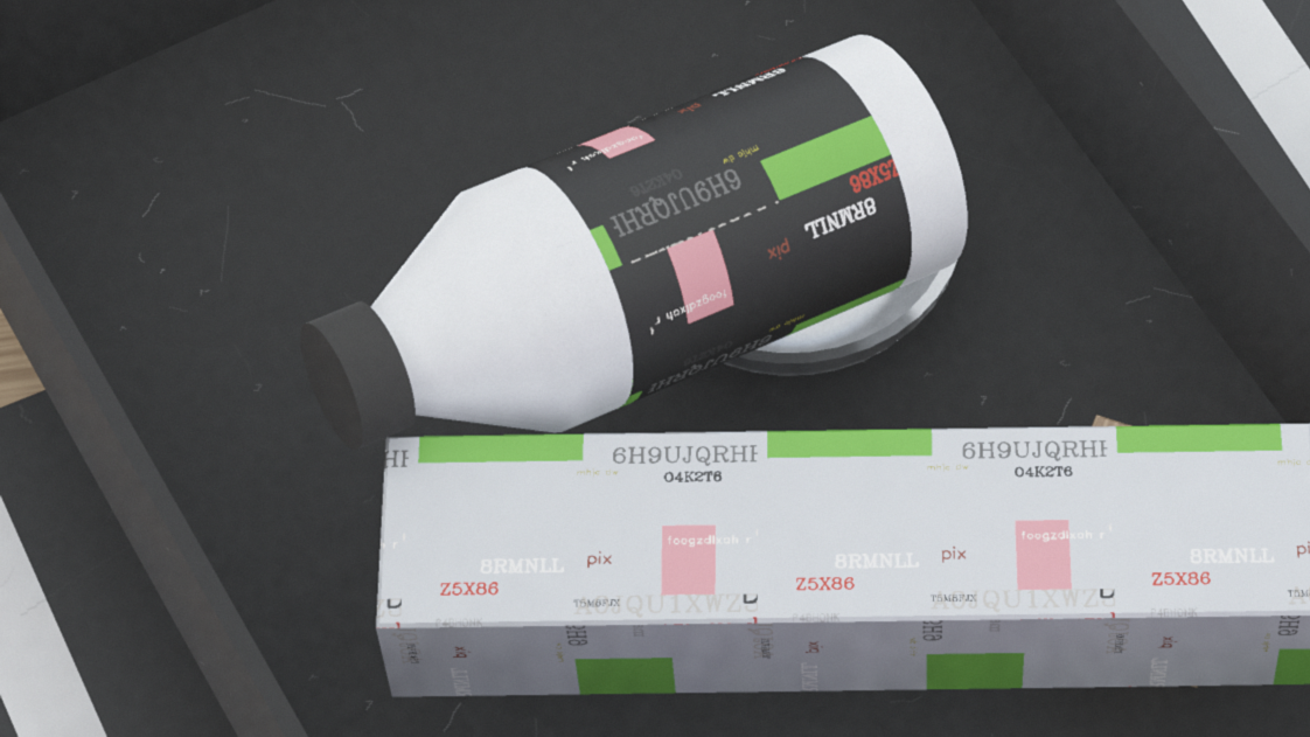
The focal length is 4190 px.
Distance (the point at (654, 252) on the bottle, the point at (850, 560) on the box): 81 millimetres
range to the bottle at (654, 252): 923 millimetres
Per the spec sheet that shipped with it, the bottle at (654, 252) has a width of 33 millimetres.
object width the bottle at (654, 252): 33 millimetres
